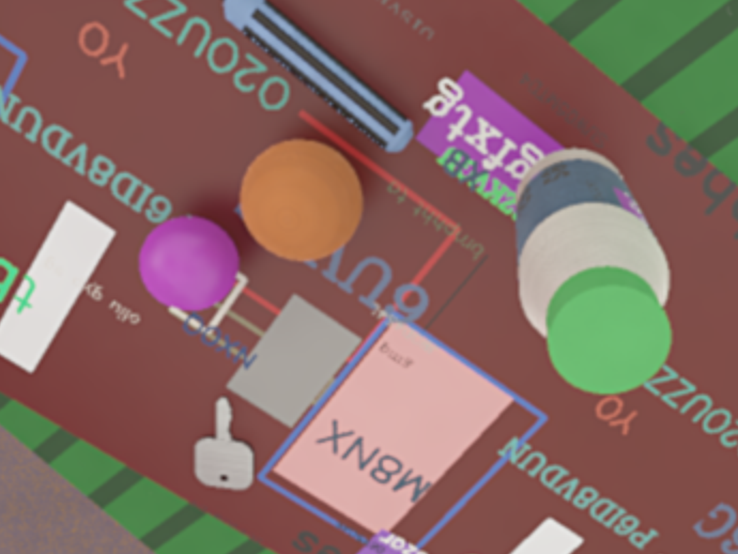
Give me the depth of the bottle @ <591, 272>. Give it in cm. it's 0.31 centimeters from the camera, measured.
That 0.31 centimeters doesn't fit this picture. I'd estimate 18.8 centimeters.
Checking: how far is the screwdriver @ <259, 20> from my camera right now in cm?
The camera is 26.8 centimeters from the screwdriver @ <259, 20>.
